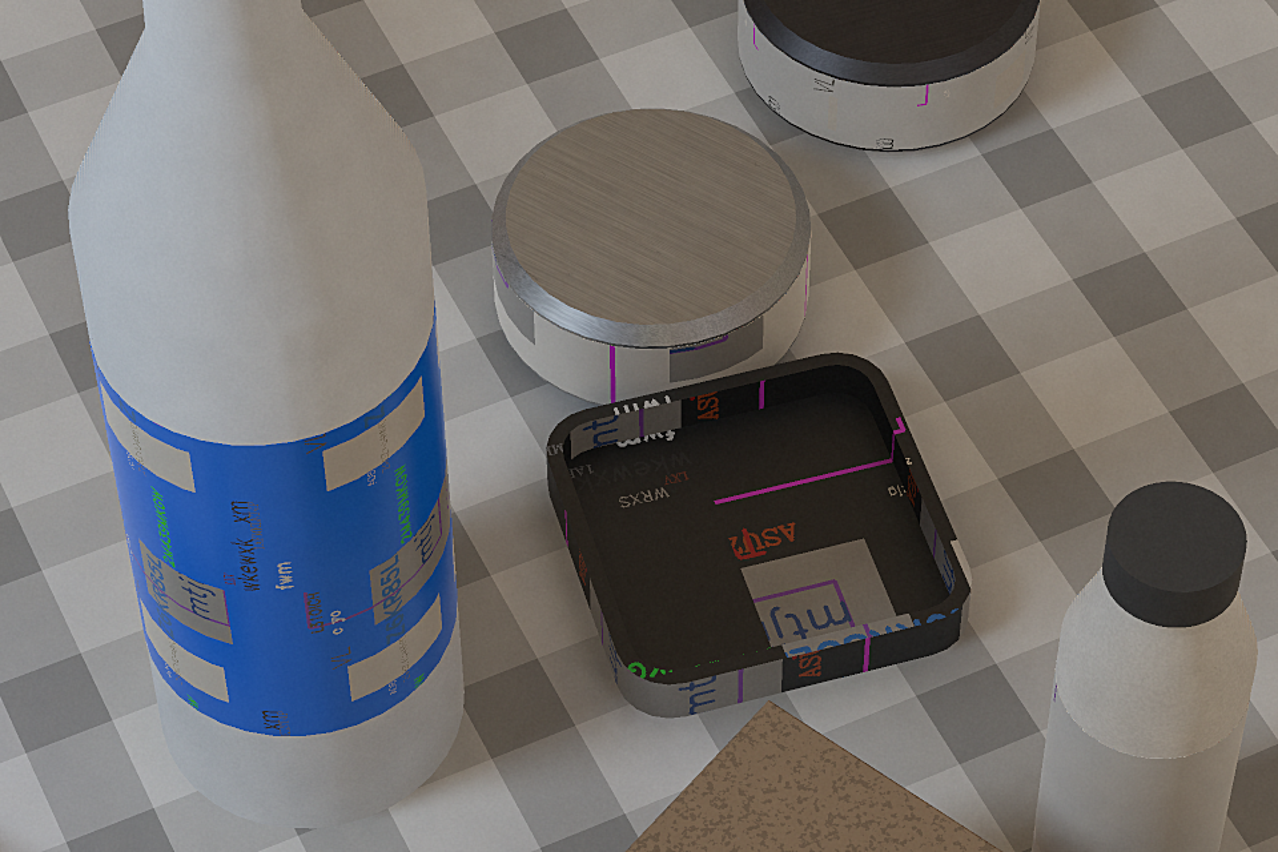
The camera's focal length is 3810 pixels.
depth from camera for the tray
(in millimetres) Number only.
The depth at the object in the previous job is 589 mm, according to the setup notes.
982
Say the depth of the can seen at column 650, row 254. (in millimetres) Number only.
1000
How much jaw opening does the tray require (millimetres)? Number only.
94
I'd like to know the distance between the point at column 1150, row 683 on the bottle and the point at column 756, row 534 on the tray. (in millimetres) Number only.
173
